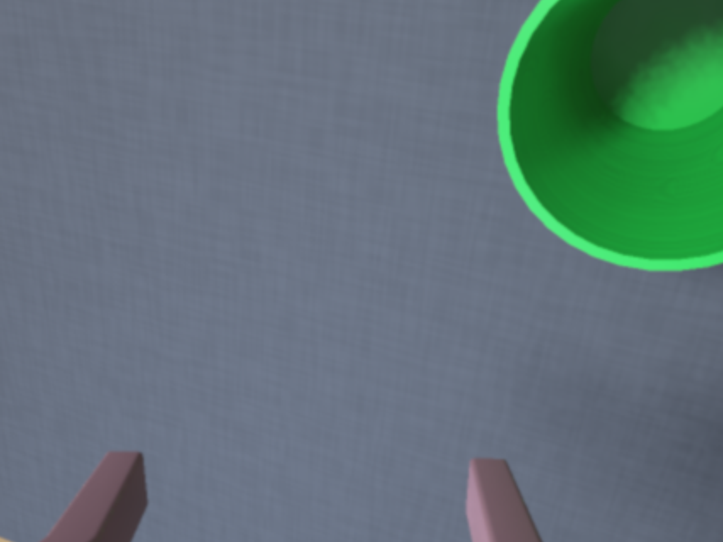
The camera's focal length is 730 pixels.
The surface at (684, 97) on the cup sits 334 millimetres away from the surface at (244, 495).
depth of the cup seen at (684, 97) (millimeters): 269
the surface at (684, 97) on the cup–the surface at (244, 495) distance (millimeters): 334
